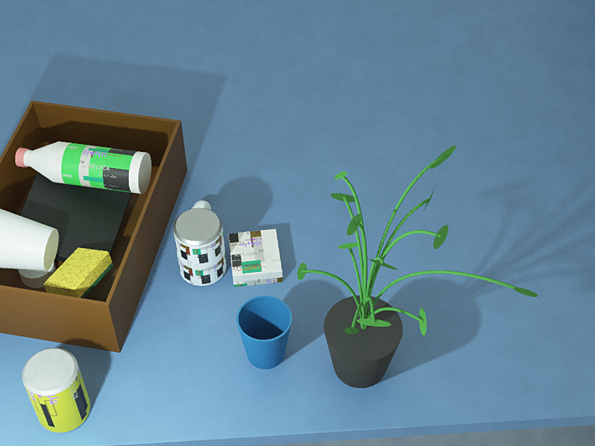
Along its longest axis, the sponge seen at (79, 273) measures 0.09 m.
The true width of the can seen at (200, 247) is 0.07 m.
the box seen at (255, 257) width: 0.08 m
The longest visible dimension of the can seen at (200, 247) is 0.13 m.
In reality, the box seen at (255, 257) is 0.08 m wide.
